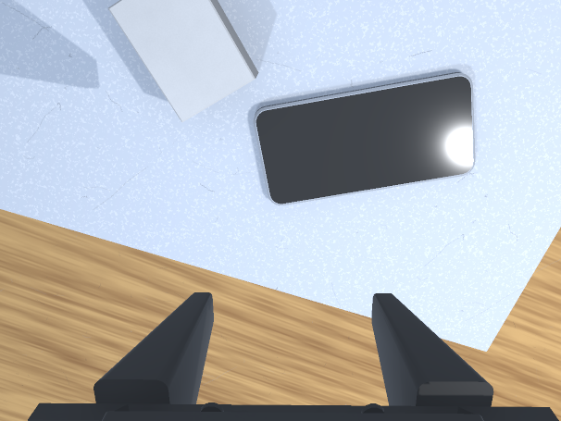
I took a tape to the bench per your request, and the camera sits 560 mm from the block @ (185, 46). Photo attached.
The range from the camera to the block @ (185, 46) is 560 mm.
